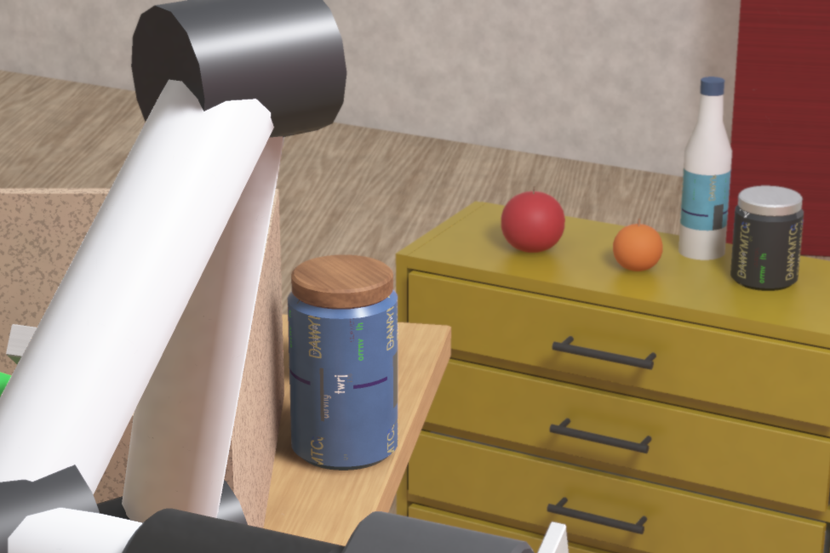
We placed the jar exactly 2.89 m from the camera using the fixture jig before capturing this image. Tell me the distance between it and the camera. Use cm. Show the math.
Depth = 289.0 cm (as stated)
So the depth is 289.0 cm.
